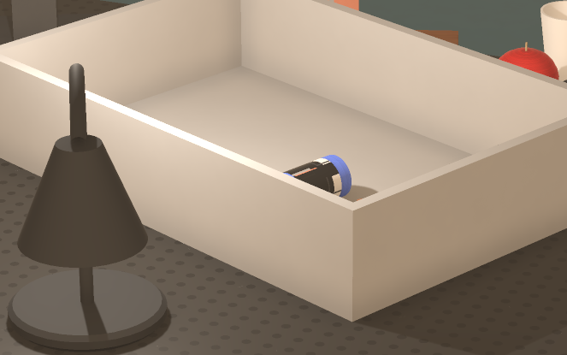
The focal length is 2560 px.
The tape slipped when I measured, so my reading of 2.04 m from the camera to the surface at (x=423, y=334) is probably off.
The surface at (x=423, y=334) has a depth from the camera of 2.49 m.
